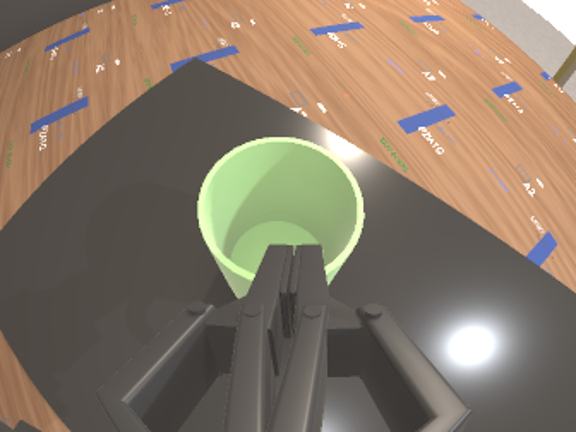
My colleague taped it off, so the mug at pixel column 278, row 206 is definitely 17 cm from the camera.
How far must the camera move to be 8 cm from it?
9 cm.
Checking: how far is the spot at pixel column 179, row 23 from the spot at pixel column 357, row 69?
20.3 cm.
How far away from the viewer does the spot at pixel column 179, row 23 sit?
28.7 cm.
